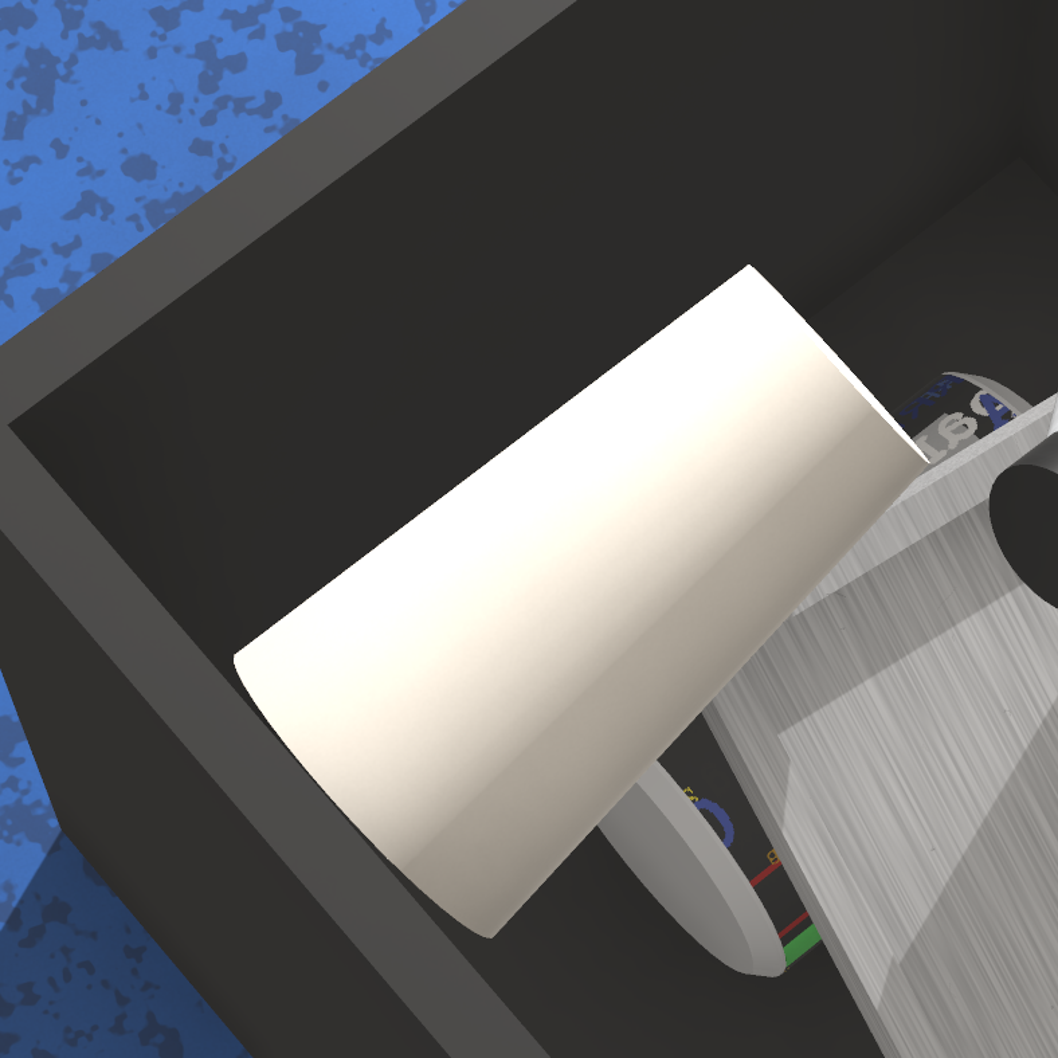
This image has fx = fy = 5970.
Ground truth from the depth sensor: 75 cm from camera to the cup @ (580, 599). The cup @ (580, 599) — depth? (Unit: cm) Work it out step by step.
Distance ≈ 75.0 cm (as stated)
No estimate is needed, so the answer is 75.0 cm.
